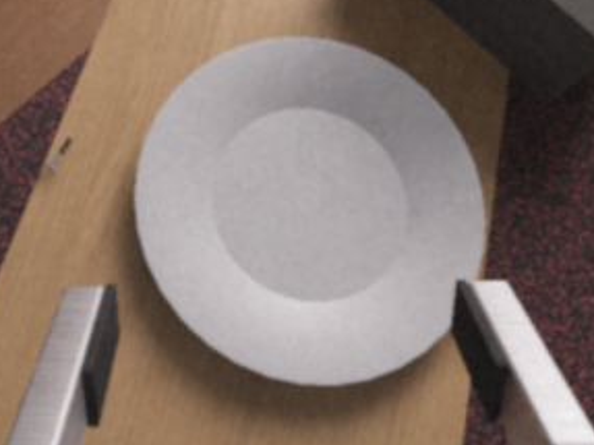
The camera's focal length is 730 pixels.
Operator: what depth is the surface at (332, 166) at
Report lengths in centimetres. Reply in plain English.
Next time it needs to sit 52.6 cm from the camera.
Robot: The surface at (332, 166) is at a depth of 49.5 centimeters.
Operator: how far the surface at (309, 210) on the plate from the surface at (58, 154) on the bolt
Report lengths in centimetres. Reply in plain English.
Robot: The vector from the surface at (309, 210) on the plate to the surface at (58, 154) on the bolt has a length of 16.6 centimeters.
